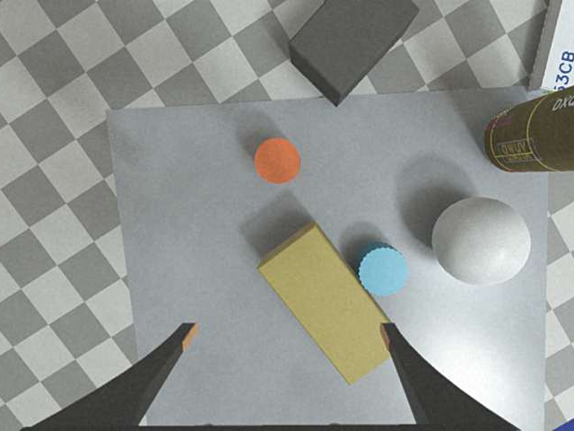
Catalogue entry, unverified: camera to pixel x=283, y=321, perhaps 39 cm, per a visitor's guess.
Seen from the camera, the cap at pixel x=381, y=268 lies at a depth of 25.8 cm.
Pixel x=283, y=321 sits 29.3 cm from the camera.
